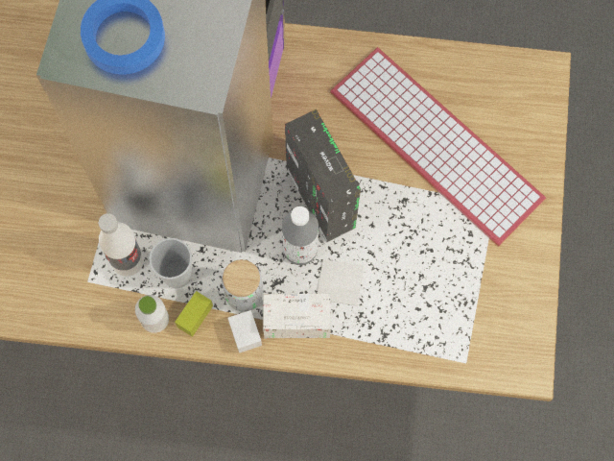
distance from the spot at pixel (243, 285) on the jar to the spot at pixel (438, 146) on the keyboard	47 centimetres
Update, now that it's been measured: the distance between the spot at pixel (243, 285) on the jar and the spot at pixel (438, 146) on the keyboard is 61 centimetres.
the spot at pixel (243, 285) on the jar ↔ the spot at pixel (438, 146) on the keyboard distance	61 centimetres
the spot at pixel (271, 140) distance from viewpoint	287 centimetres
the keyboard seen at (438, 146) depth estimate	289 centimetres
